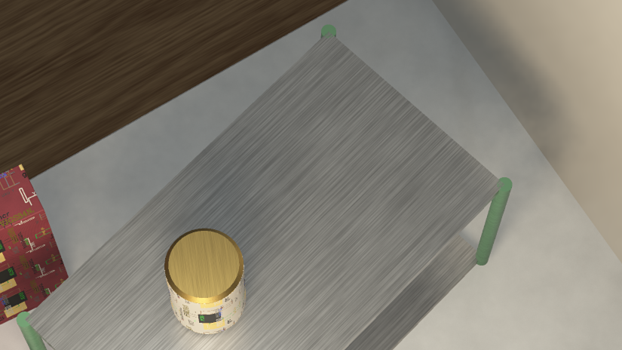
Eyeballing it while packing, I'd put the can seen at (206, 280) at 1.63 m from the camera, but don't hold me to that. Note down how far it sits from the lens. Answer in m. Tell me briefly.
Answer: Its depth is about 1.7 m.
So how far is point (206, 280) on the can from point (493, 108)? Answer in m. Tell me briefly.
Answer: 0.57 m
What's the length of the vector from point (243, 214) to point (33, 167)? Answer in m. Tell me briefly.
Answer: Roughly 1.26 m.
